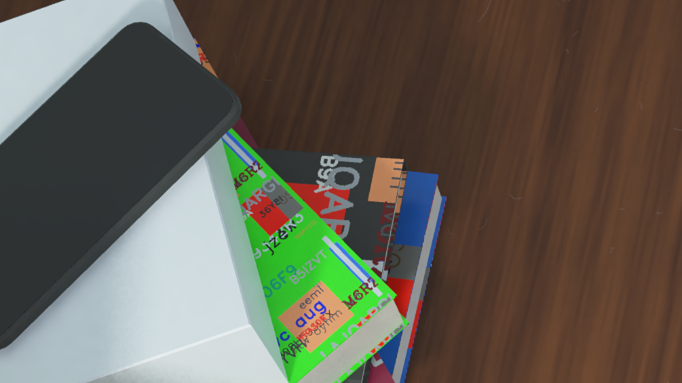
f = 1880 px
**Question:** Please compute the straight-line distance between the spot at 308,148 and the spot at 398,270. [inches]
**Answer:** 4

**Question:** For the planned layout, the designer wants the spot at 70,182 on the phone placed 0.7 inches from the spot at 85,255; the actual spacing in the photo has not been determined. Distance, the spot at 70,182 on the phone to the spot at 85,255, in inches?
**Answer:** 1.4

